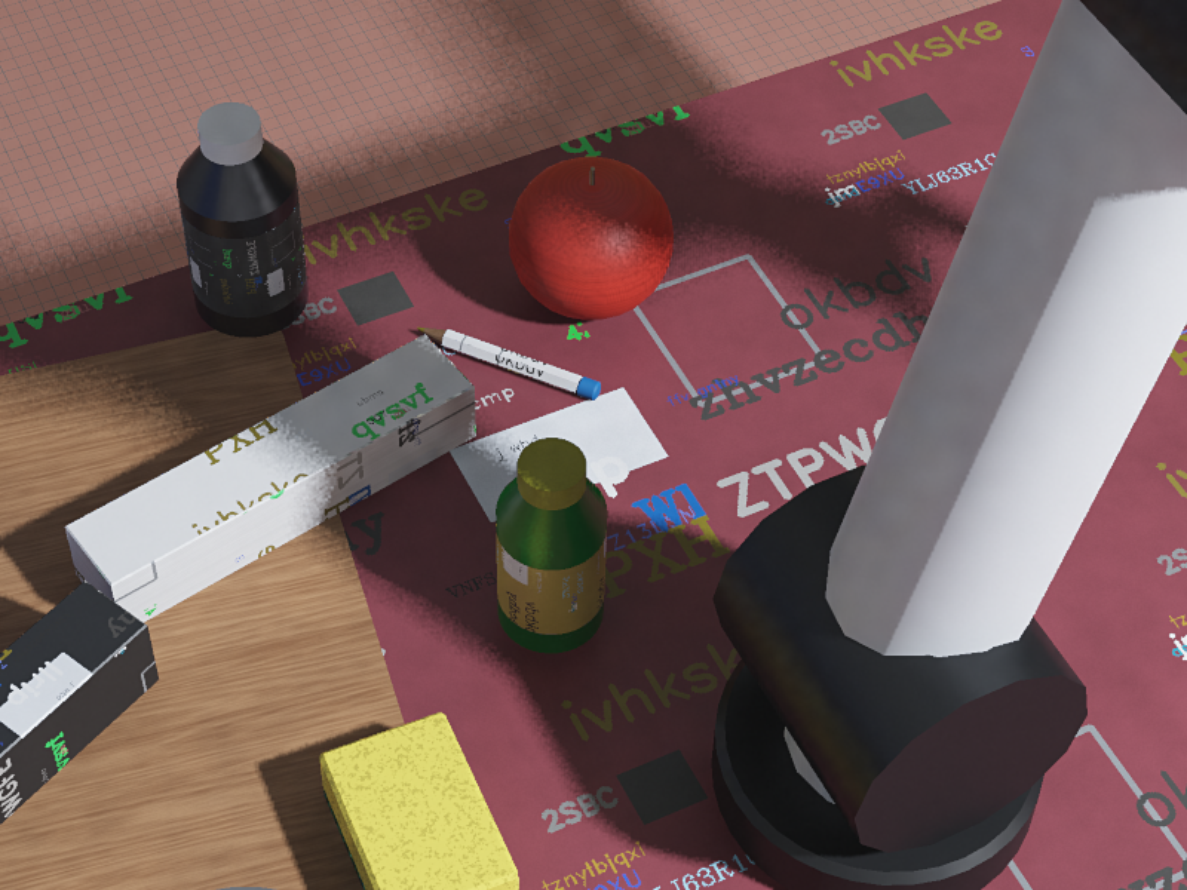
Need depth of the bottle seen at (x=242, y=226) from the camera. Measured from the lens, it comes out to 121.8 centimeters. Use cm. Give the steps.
Distance from the camera: about 121.8 cm (from the question)
Answer: 121.8 cm
